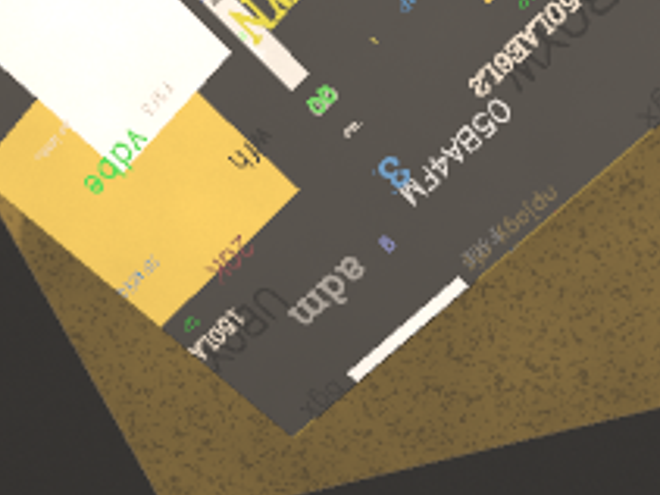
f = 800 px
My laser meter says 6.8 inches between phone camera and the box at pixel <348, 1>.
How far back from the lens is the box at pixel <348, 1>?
That's given as 6.8 inches.
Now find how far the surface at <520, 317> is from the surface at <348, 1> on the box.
It comes to 5.4 inches.
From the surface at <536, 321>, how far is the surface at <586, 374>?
It comes to 1.1 inches.
